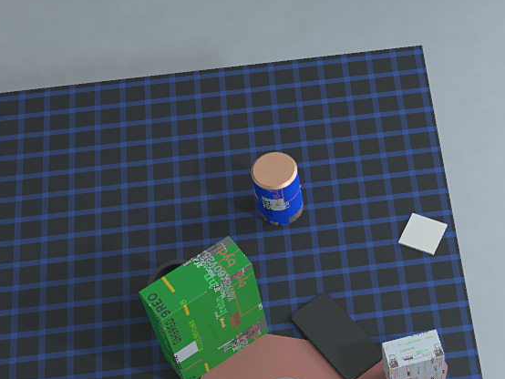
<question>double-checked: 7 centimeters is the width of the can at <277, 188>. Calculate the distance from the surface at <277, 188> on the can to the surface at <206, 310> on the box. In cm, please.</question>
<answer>Roughly 27 centimeters.</answer>
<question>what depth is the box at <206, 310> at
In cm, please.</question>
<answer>Roughly 176 centimeters.</answer>
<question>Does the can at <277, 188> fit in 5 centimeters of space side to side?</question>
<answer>No.</answer>
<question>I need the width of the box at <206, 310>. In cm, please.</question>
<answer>Roughly 16 centimeters.</answer>
